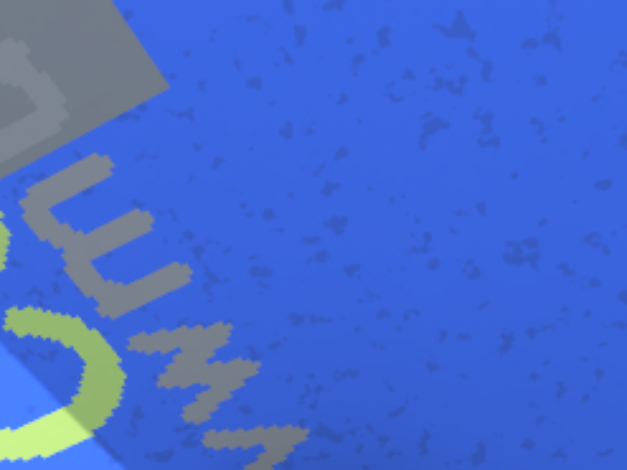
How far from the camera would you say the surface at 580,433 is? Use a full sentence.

The distance from the camera to the surface at 580,433 is 85 millimetres.

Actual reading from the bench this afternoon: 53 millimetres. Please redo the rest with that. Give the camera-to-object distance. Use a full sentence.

The z-distance from the camera to the surface at 580,433 is 53 millimetres.

